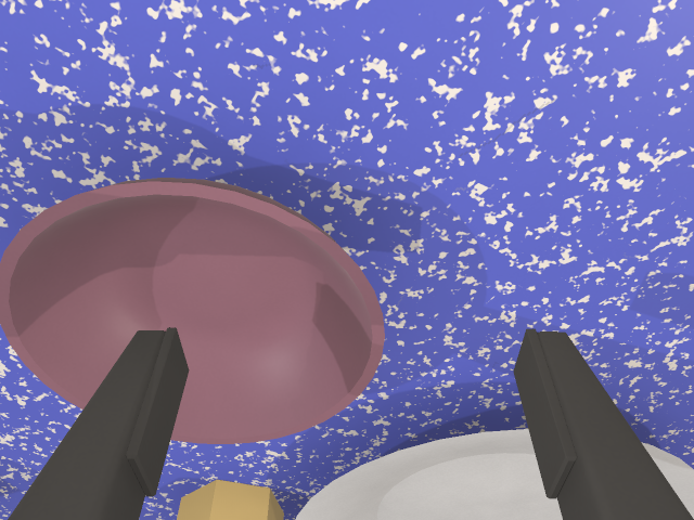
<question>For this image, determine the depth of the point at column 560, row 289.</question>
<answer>0.163m</answer>
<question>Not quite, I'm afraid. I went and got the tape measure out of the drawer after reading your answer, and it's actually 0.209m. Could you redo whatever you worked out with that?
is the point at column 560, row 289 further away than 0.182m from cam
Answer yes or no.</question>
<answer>yes</answer>
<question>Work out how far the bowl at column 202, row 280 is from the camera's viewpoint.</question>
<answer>0.197m</answer>
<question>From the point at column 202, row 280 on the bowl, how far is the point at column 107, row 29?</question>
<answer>0.084m</answer>
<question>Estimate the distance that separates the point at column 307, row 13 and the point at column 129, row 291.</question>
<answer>0.114m</answer>
